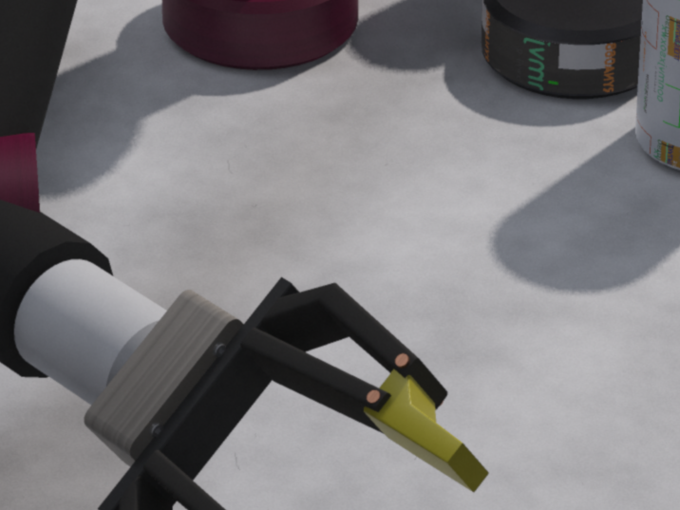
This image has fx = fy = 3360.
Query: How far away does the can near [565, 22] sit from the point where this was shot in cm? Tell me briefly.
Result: Maybe 147.9 centimetres.
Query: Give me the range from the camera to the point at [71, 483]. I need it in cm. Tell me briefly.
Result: 126 centimetres from the camera.
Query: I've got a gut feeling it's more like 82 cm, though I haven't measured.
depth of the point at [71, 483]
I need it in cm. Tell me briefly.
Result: 126 centimetres.
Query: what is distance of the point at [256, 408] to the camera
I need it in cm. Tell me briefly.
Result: Around 129.9 centimetres.
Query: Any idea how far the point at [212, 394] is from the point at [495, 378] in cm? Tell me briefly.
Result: Close to 22.7 centimetres.
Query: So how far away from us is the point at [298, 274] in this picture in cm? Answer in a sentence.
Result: That's 137.7 centimetres.
